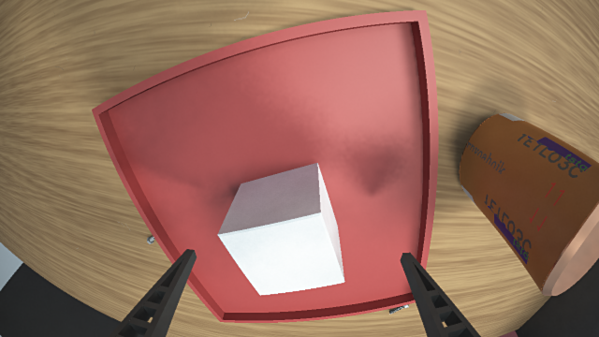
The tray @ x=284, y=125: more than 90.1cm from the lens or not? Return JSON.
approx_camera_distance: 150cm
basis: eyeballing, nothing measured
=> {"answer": false}
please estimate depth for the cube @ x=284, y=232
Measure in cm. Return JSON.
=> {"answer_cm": 11.1}
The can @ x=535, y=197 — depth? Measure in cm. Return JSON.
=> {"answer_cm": 7.7}
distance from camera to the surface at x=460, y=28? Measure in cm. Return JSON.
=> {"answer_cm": 11.2}
